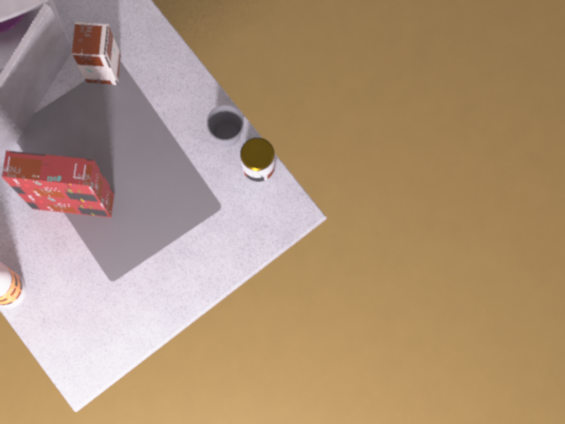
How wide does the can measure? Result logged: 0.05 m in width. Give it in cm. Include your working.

Physical size ≈ 5.0 cm (your figure)
There's nothing to calculate: the width is 5.0 cm.
